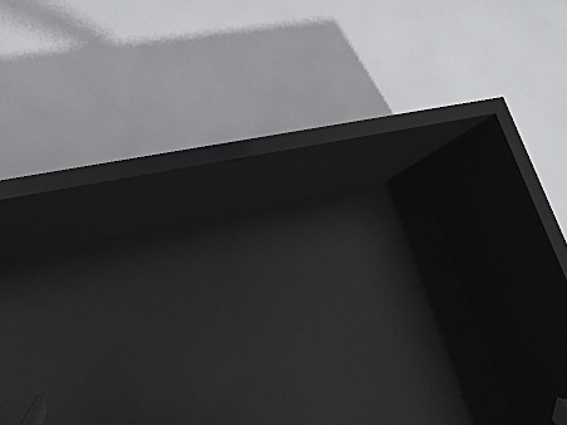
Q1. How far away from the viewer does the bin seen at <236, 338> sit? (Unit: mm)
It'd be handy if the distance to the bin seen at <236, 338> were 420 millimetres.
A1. 228 millimetres

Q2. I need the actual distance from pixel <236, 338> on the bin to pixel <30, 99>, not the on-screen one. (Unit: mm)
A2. 142 millimetres

